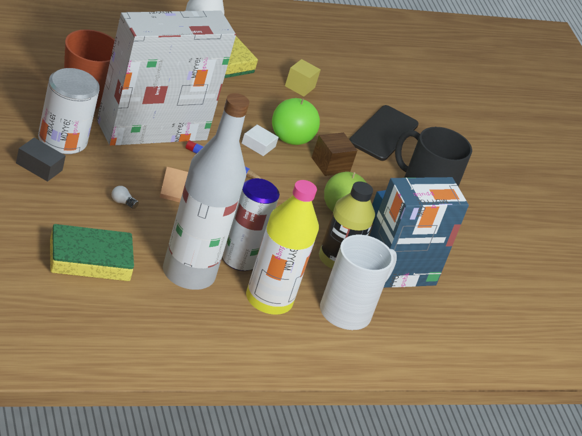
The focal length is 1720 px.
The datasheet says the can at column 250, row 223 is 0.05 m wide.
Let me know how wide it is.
0.05 m
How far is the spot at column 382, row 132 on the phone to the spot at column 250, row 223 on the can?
~0.5 m
